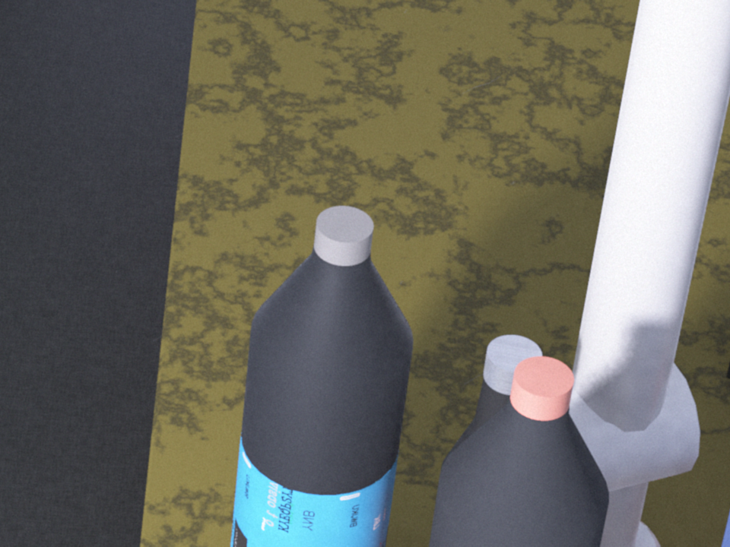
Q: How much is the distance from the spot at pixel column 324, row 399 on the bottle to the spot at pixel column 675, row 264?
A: around 0.7 feet
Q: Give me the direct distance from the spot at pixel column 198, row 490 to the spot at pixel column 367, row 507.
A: around 0.7 feet
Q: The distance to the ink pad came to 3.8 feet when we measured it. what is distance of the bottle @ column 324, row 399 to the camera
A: around 5.4 feet
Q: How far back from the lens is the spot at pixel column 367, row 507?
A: around 5.6 feet
